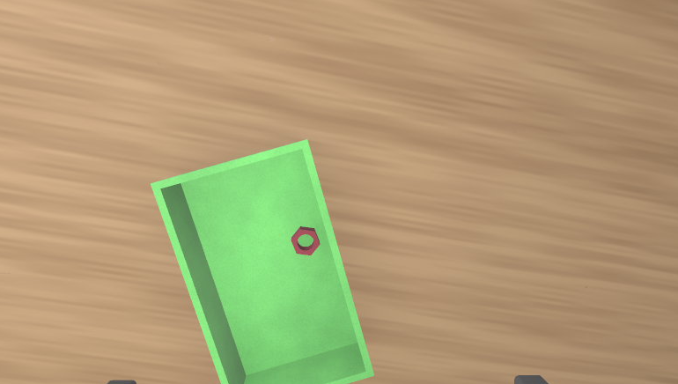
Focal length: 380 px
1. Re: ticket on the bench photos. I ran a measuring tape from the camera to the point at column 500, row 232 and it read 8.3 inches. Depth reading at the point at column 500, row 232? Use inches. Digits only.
8.3
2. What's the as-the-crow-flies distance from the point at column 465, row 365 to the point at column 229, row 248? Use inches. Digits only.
5.9
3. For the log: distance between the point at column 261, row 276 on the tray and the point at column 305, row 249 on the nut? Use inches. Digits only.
1.1
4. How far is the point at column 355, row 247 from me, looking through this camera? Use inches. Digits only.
8.1
